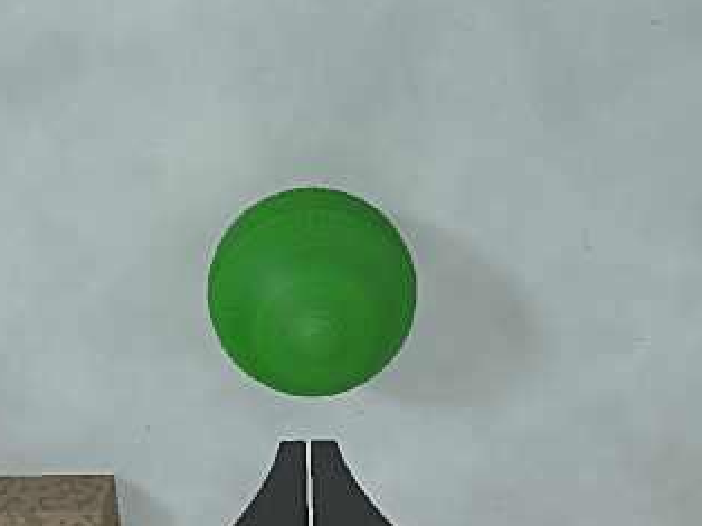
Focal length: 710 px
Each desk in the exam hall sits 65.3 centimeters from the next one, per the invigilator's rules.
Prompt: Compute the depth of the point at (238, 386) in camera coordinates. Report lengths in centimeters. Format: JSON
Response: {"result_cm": 27.3}

